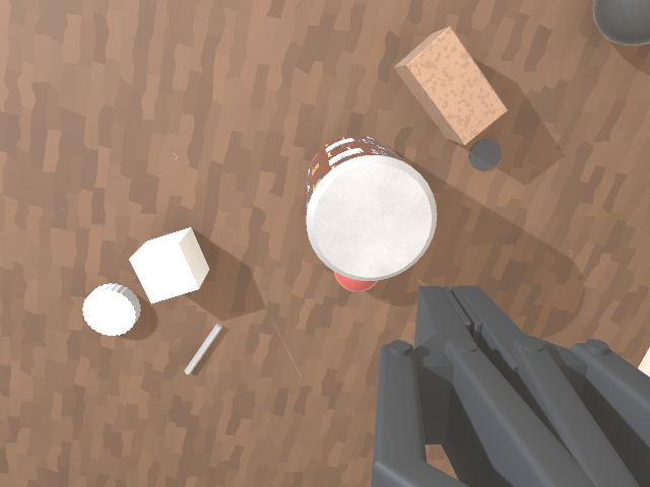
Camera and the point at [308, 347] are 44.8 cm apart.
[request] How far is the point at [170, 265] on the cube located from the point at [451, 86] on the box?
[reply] 25.6 cm
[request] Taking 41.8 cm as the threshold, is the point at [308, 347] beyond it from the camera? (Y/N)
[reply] Y
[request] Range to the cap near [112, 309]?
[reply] 41.2 cm
